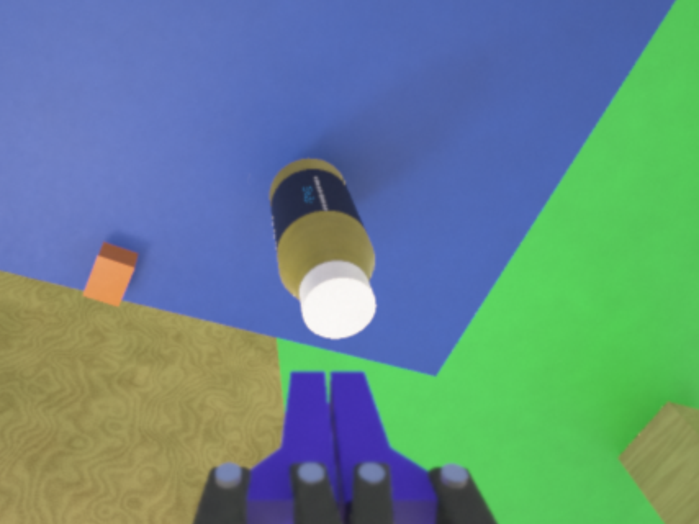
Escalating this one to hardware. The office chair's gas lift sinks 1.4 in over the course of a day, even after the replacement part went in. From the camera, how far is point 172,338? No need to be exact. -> Approximately 30 in
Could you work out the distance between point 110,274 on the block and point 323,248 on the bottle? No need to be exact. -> Approximately 6 in
